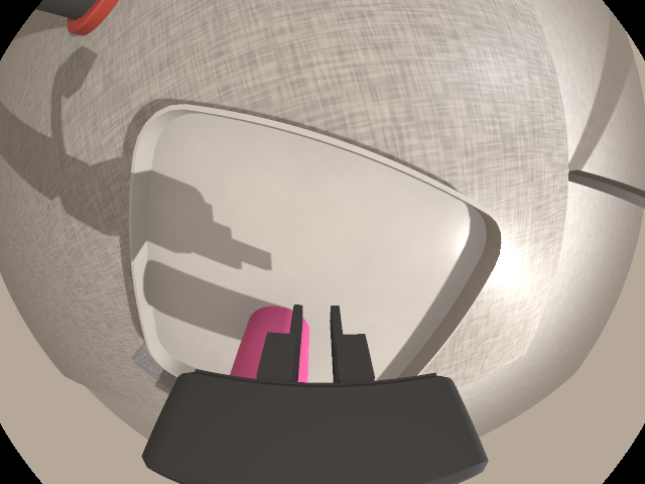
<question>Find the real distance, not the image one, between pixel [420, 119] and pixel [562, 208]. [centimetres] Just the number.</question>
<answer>21.1</answer>
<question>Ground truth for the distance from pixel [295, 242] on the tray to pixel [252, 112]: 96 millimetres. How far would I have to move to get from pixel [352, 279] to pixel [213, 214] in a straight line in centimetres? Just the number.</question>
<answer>11.6</answer>
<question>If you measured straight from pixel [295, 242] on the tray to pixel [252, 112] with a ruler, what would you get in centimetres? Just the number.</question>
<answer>9.6</answer>
